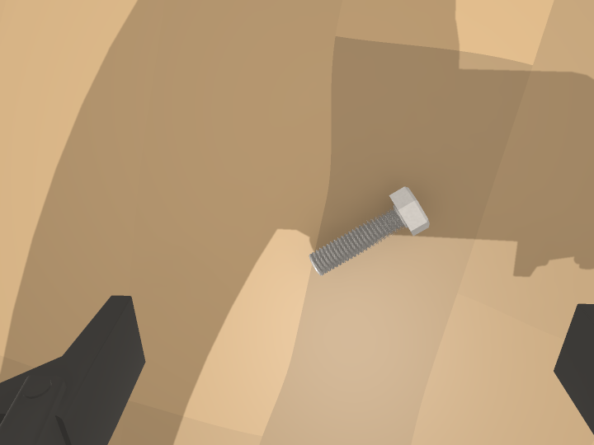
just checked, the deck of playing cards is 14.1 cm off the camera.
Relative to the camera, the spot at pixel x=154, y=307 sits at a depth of 15.3 cm.
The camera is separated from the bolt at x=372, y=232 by 13.2 cm.
